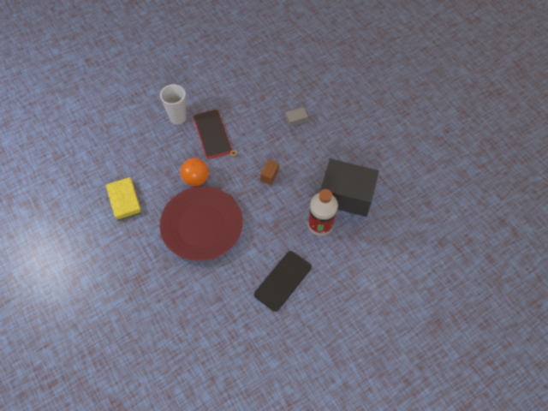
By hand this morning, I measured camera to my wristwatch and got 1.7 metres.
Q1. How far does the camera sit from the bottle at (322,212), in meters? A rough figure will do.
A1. 1.4 metres

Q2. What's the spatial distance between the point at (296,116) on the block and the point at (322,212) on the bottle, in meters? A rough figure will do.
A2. 0.4 metres

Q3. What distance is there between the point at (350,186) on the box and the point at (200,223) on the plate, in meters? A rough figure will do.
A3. 0.4 metres

